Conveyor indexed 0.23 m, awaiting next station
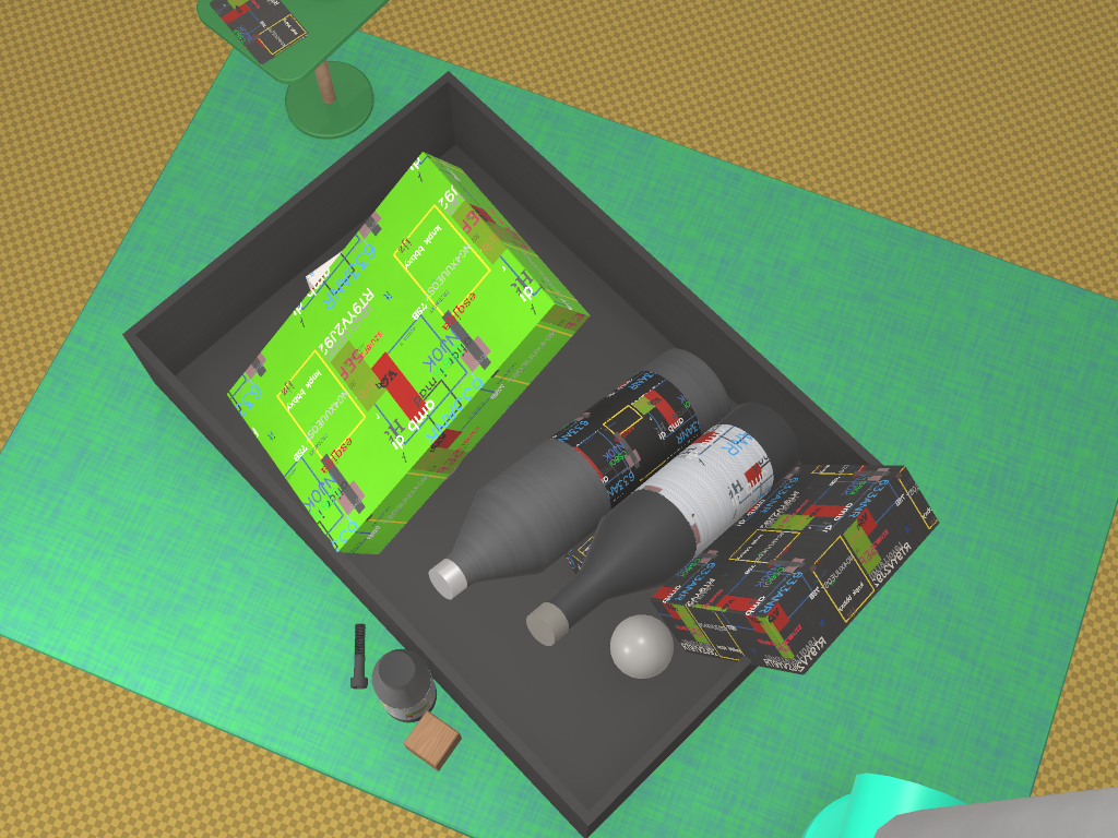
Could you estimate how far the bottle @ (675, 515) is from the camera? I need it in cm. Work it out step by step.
True span ≈ 7.4 cm
Opposite edges: (631, 494), (688, 563)
Span in the image = √((688 − 631)² + (563 − 494)²) = 89 px
Focal length ≈ 1520 px
Distance from the camera = focal length × true span / span in the image = 1520 × 7.4 / 89 = 126.4 cm
